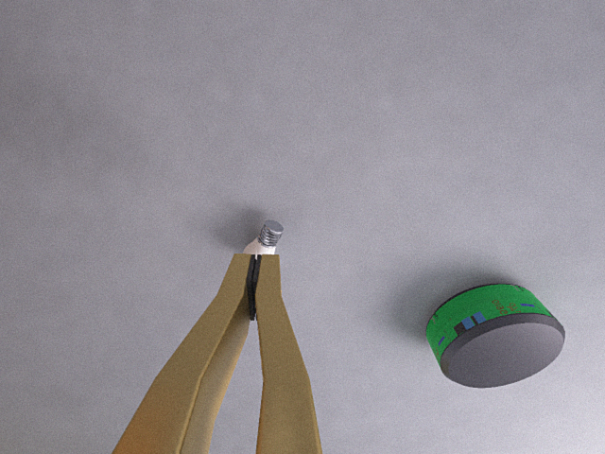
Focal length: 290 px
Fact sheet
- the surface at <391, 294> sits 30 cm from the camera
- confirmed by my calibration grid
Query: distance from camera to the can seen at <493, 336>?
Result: It's 26.5 cm away.
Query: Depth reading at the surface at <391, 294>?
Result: The stated value is 30 cm.
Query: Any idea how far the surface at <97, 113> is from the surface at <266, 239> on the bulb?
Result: Straight line: 14.2 cm.
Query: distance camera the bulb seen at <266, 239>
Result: Depth: 23.2 cm.
